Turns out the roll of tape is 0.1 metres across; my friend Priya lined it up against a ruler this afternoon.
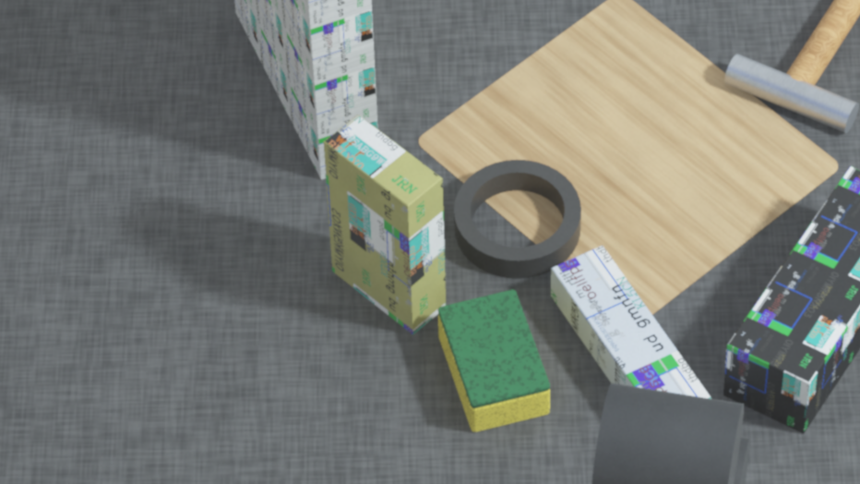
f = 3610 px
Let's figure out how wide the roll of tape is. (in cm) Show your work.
Physical size = 10.0 cm (given)
So the width is 10.0 cm.
